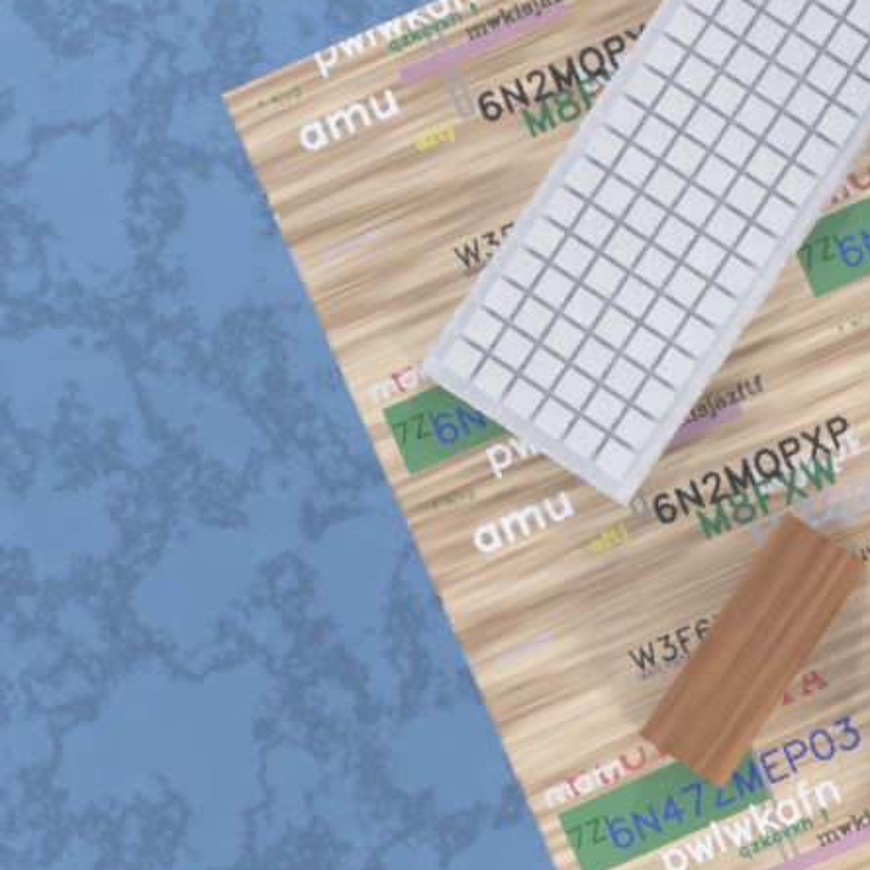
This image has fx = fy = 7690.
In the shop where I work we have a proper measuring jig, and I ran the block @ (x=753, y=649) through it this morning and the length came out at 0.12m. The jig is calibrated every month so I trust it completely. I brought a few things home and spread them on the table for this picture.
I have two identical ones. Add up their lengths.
0.24m
